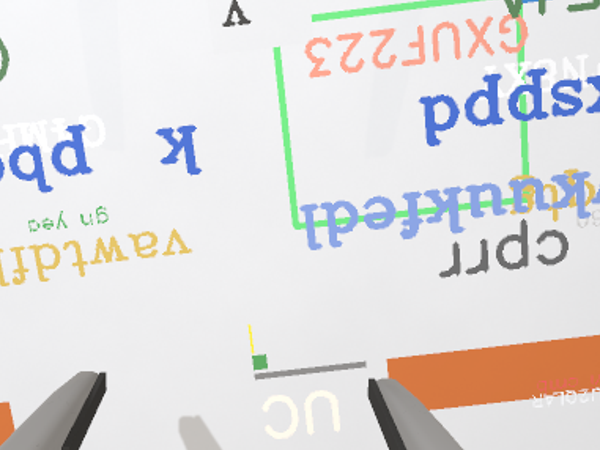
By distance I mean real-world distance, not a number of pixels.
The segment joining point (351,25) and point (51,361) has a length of 12.8 cm.
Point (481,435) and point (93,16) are 16.4 cm apart.
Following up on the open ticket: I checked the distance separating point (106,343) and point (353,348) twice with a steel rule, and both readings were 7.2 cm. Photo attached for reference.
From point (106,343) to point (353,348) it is 7.2 cm.
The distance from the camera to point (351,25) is 16.6 cm.
